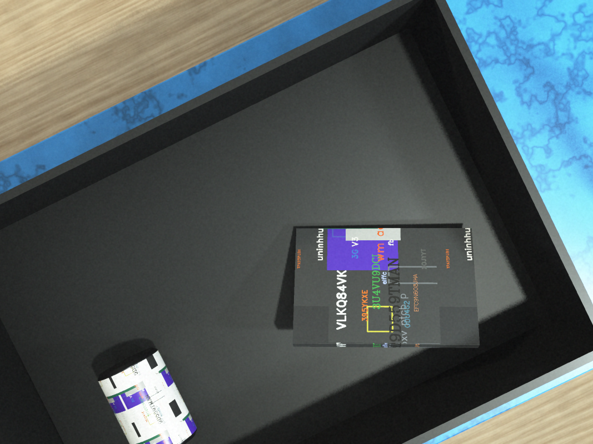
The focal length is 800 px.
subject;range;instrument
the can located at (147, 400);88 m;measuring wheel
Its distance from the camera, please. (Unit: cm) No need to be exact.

Roughly 88 centimetres. The 88 m figure must have the wrong number or unit.

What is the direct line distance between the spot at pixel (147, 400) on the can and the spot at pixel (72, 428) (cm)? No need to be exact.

14 centimetres

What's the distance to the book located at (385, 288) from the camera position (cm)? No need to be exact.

89 centimetres

